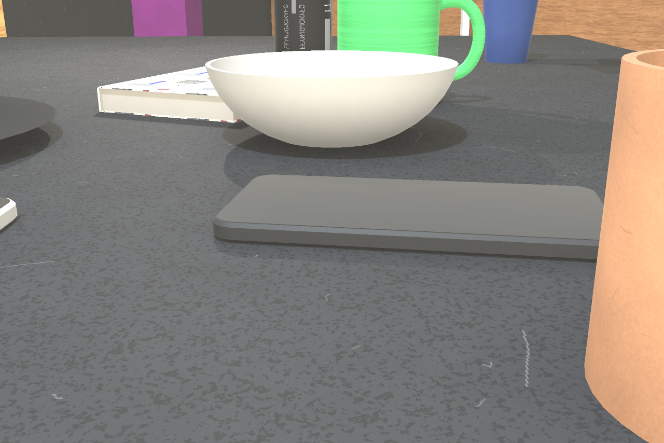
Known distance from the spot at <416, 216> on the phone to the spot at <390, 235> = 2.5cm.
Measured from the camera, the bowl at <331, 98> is 46.1cm away.
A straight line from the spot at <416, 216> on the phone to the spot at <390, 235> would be 2.5cm long.
